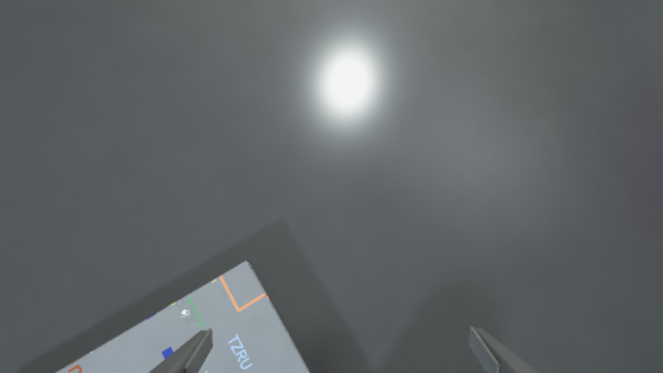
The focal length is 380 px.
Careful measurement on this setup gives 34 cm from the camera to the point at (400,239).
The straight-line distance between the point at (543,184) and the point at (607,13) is 25.9 cm.
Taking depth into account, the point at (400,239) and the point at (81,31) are 38.4 cm apart.
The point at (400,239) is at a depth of 34 cm.
